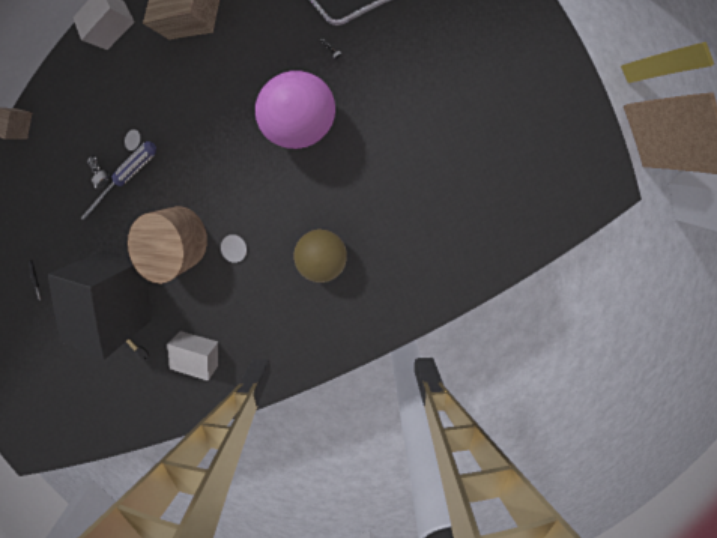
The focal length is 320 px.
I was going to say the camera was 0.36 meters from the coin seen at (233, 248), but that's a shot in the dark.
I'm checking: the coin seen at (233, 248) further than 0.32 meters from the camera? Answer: Nope
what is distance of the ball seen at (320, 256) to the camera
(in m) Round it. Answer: 0.23
